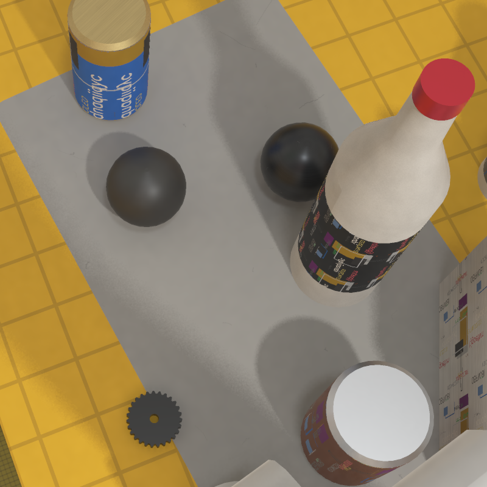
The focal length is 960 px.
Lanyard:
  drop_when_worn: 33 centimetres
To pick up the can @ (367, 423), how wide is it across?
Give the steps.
Distance from the camera ≈ 65.5 cm
Edges: (328, 387), (405, 463)
Span in the image = sqrt((405 - 328)^2 + (463 - 387)^2) = 108 px
Actual span = distance from the camera * span in the image / focal length = 65.5 * 108 / 960 = 7.4 cm
